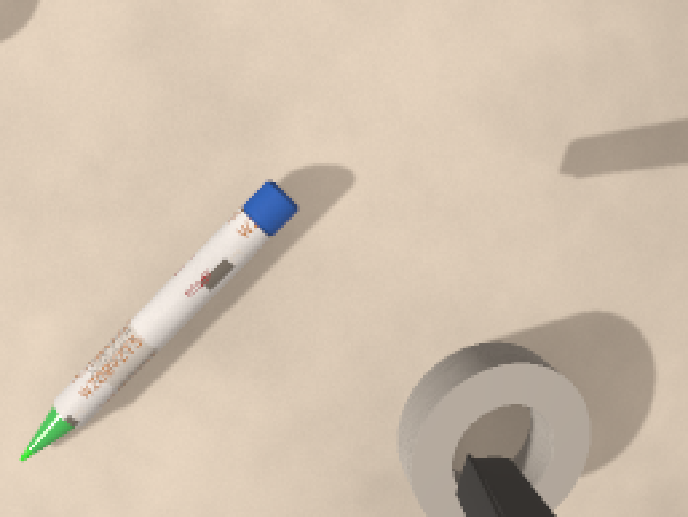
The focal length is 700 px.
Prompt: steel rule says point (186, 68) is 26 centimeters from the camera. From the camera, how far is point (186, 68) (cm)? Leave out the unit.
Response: 26

